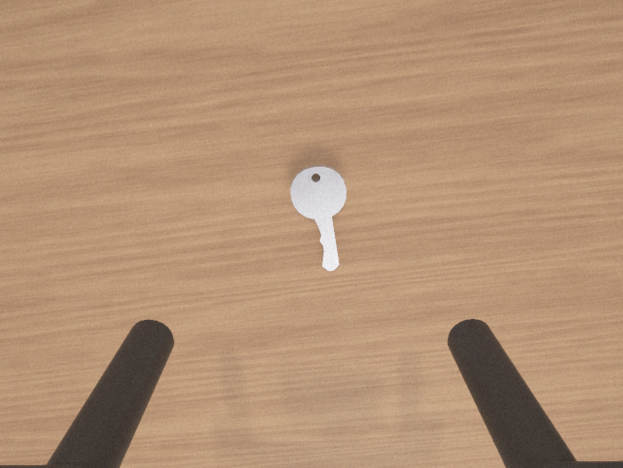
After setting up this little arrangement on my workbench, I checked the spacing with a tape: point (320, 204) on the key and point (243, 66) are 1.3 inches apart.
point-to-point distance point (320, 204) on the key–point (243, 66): 1.3 inches.
